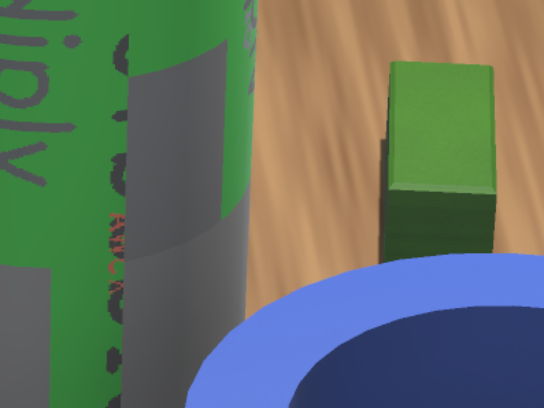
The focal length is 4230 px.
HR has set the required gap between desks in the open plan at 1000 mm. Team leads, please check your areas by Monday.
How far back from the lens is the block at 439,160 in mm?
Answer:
Approx. 798 mm
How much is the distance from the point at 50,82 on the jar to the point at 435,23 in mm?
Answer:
Approx. 205 mm
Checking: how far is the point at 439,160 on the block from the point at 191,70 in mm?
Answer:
Approx. 106 mm
